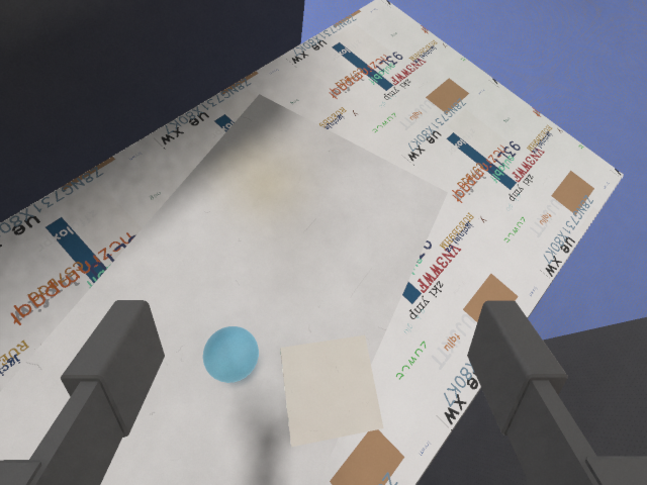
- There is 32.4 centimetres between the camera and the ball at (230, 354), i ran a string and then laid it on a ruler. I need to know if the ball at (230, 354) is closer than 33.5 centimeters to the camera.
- Yes.
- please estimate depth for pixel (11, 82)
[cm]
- 47.6 centimeters from the camera.
